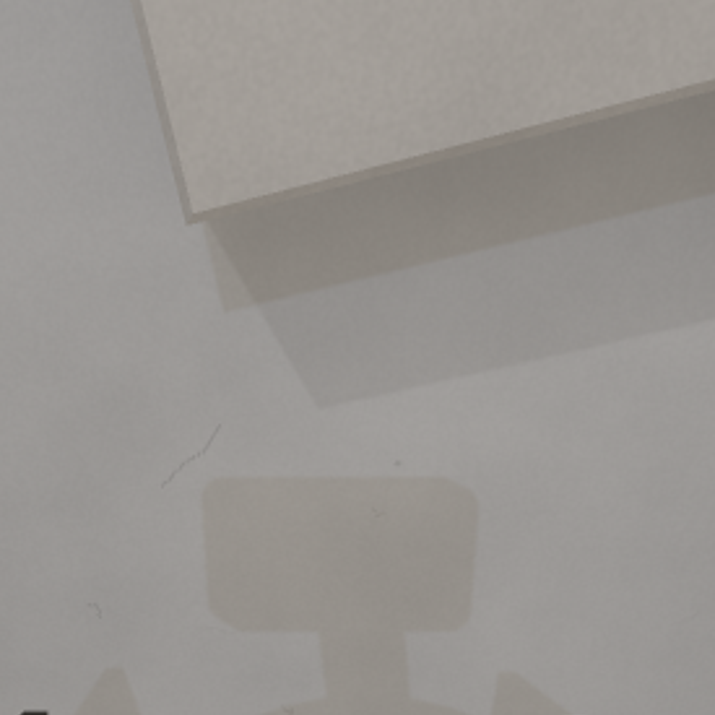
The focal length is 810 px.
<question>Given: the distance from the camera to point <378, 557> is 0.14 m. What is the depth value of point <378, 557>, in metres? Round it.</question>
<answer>0.14 m.</answer>
